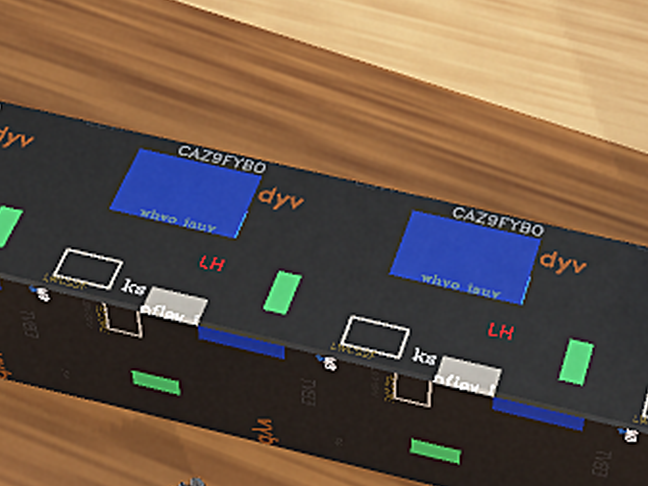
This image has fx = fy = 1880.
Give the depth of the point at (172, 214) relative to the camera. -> 41 centimetres.
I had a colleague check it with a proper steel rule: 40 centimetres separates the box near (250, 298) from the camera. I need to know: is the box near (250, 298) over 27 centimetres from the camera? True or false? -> True.
